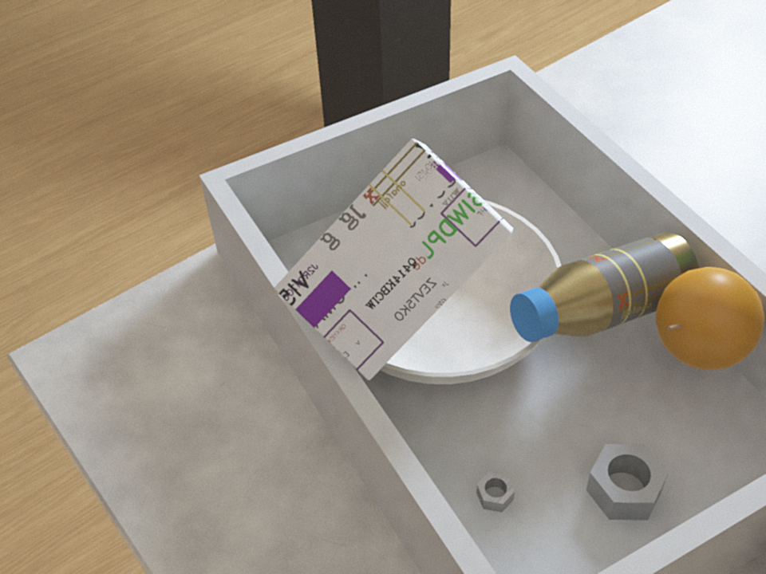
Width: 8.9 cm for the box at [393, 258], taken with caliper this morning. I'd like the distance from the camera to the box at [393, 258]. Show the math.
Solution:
Physical span = 8.9 cm (your figure)
Edges: (344, 212), (441, 305)
Span in pixels = √((441 - 344)² + (305 - 212)²) = 134 px
Focal length ≈ 970 px
Distance = focal length × physical span / span in pixels = 970 × 8.9 / 134 = 64.4 cm
